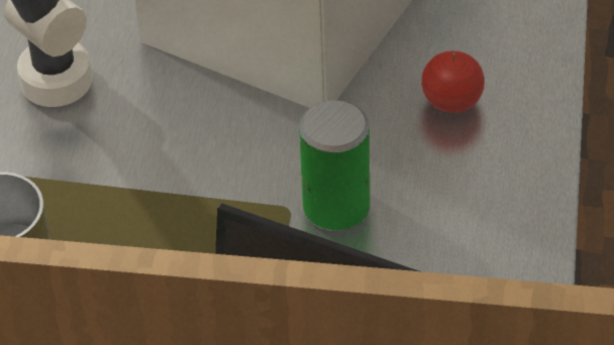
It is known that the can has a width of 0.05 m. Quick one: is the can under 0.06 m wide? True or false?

True

